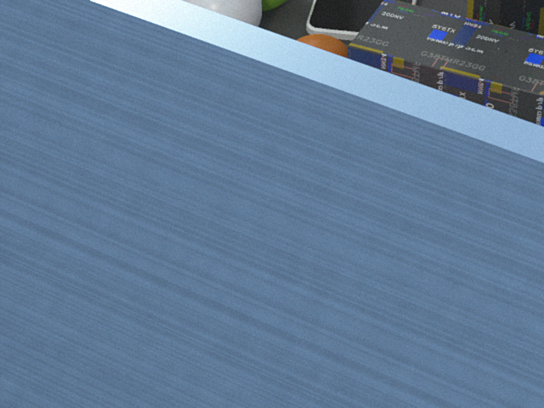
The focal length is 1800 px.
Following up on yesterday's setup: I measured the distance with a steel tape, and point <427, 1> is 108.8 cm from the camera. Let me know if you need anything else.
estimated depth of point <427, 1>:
108.8 cm
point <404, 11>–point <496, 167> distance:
46 cm
